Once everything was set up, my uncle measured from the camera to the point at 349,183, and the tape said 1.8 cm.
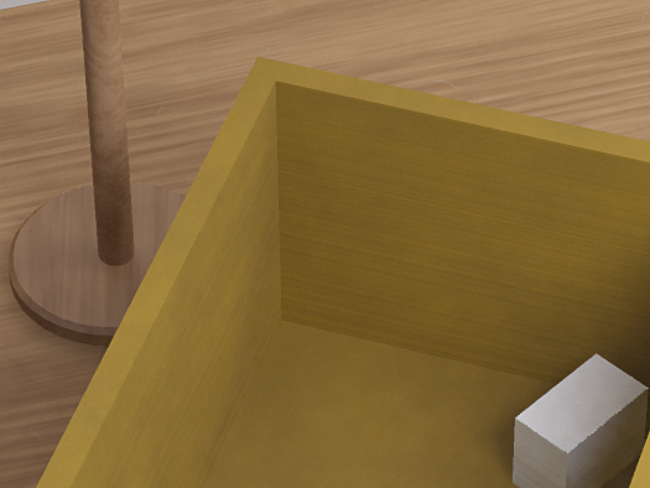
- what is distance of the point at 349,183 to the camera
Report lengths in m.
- It looks closer to 1.84m, so I'd double-check that 1.8 cm.
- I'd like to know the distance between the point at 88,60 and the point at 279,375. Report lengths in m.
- That's roughly 0.19m.
